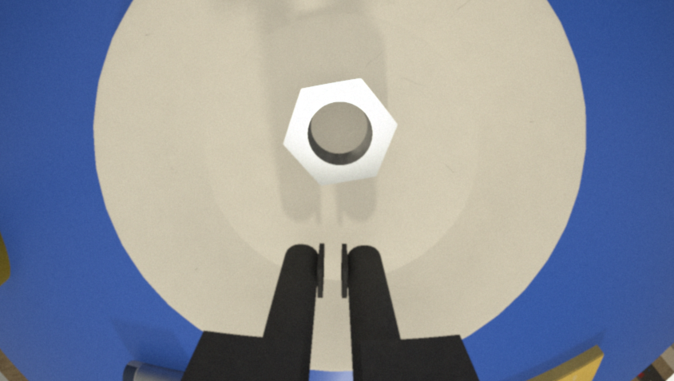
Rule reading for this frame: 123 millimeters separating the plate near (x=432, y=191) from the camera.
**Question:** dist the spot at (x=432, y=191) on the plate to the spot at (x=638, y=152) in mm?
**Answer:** 139 mm

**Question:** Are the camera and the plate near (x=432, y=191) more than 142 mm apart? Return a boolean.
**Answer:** False

